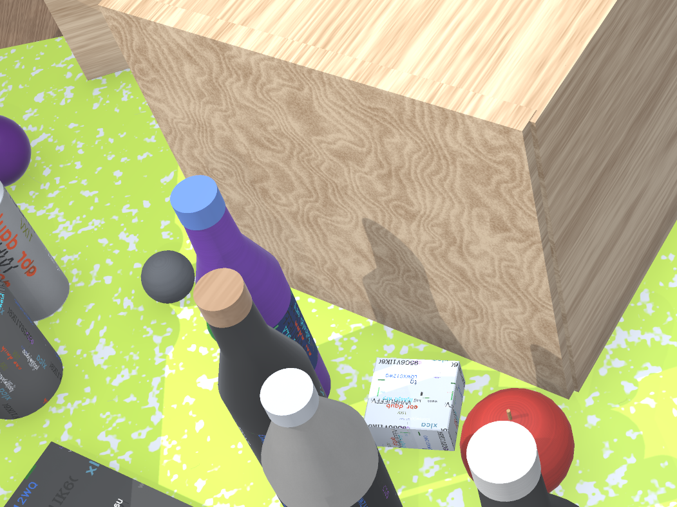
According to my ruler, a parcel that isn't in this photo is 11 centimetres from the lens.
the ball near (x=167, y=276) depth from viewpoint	98.5 centimetres
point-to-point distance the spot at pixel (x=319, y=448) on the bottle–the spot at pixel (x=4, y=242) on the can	38.1 centimetres
